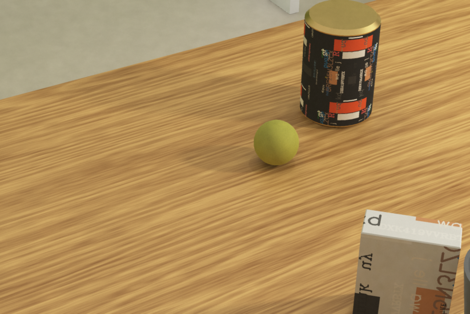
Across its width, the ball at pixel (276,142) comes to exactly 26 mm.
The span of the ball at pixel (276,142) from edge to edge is 26 mm.
